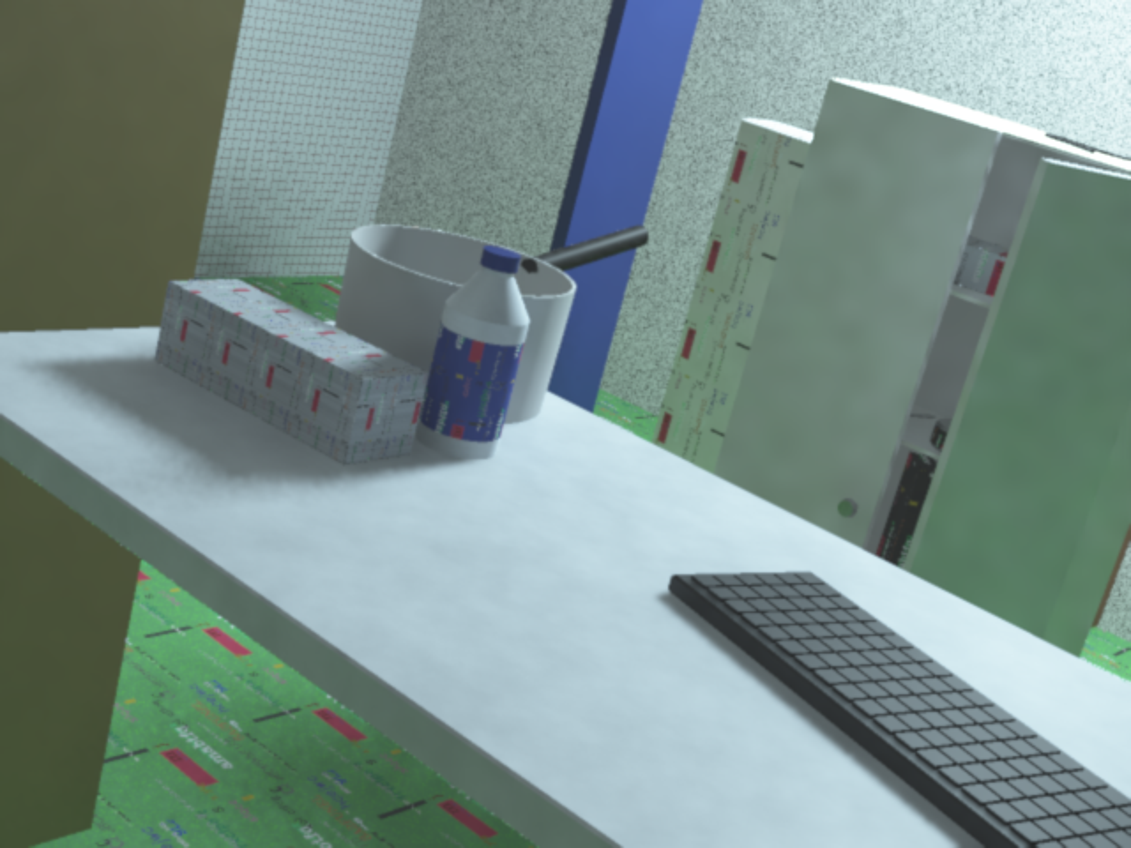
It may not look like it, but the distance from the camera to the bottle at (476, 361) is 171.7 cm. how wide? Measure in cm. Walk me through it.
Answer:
Distance from the camera ~ 171.7 cm (given)
Endpoints: (437, 341), (518, 362)
Apparent span = sqrt((518 - 437)**2 + (362 - 341)**2) = 84 px
Focal length ~ 1650 px
True span = distance from the camera * apparent span / focal length = 171.7 * 84 / 1650 = 8.7 cm
